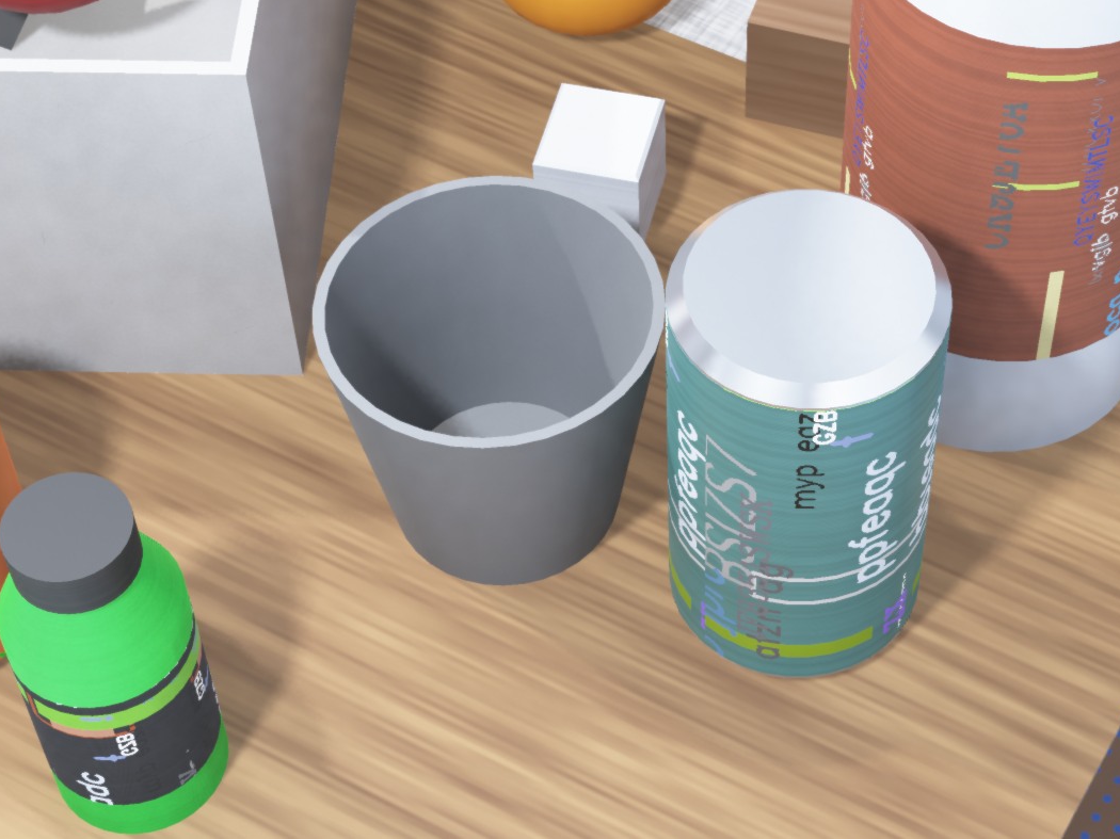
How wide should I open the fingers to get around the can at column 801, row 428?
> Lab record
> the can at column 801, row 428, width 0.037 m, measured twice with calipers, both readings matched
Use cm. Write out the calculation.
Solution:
Actual size = 3.7 cm, as given
Answer: 3.7 cm
